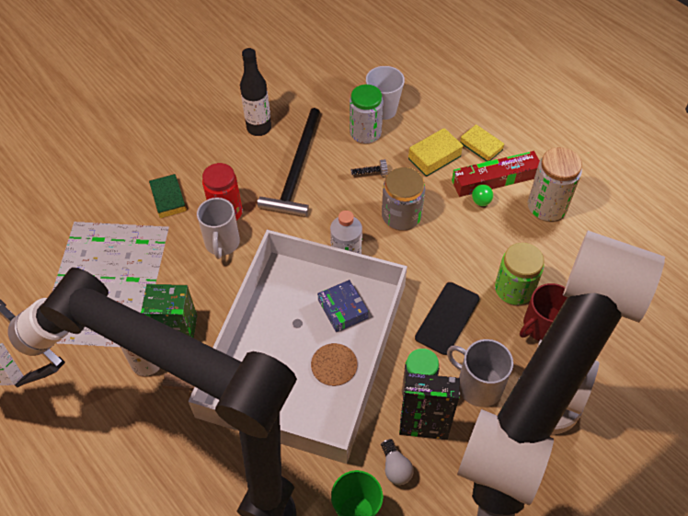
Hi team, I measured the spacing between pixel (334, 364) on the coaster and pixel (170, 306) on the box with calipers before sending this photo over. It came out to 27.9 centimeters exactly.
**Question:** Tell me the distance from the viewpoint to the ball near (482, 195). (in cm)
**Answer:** 146.6 centimeters

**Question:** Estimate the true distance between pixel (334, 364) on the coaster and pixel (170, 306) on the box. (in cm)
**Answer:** 27.9 centimeters

